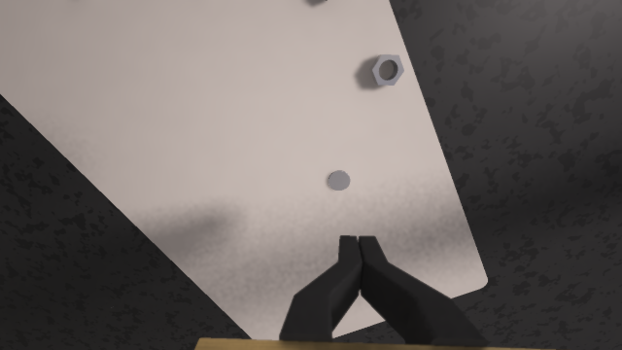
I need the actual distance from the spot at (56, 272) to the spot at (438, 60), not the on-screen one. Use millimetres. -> 422mm.
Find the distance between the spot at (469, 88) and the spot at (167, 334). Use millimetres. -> 418mm.
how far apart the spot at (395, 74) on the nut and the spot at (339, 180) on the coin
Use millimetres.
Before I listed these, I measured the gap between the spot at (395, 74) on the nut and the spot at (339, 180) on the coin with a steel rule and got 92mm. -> 92mm.
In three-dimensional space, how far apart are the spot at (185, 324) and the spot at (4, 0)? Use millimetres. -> 332mm.
